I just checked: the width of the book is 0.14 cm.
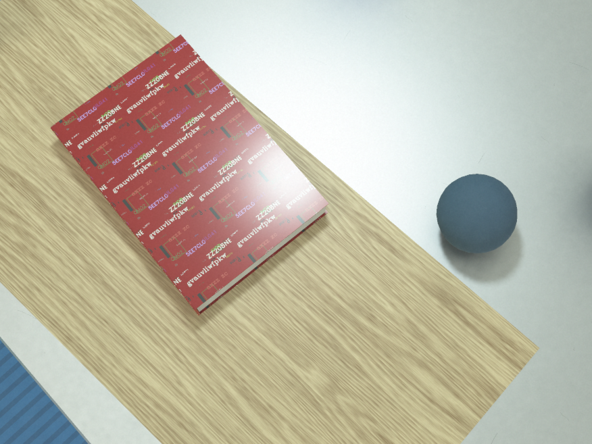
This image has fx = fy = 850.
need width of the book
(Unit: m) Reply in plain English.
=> That 0.14 cm doesn't fit this picture. I'd estimate 0.143 m.
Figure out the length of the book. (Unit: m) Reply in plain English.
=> Maybe 0.212 m.
